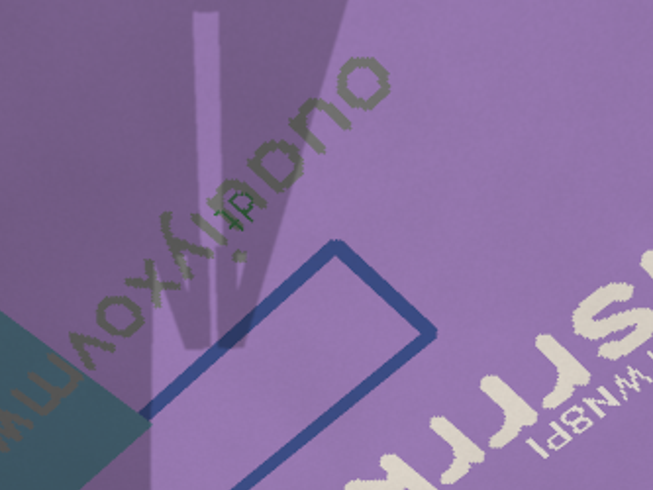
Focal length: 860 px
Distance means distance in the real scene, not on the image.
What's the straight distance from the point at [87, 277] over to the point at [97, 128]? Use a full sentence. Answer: The distance from the point at [87, 277] to the point at [97, 128] is 0.025 metres.
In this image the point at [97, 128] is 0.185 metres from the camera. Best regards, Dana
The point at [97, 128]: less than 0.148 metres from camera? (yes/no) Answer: No
